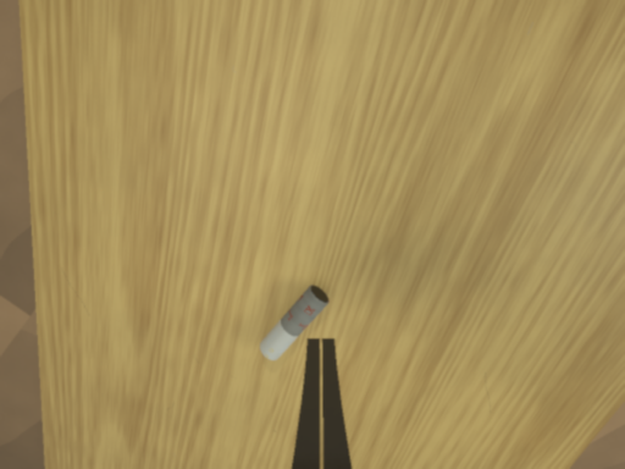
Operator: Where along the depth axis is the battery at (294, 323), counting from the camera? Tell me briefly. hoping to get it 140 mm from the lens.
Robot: The camera is 169 mm from the battery at (294, 323).
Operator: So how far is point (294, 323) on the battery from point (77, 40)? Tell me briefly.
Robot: Just about 172 mm.
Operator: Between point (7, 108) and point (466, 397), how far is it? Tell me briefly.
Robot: The distance is about 309 mm.
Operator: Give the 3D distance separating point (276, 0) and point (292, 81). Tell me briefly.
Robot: Around 32 mm, point to point.
